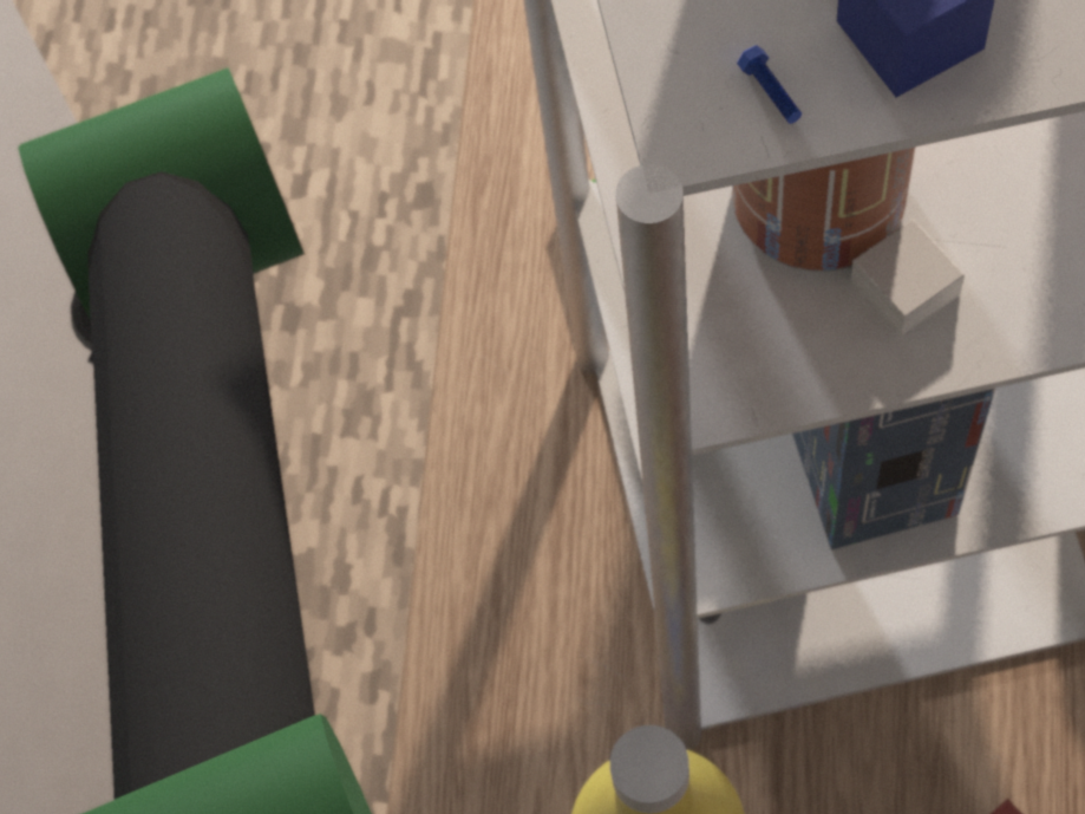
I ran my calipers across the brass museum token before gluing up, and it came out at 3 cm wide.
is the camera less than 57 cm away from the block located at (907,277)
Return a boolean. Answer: False
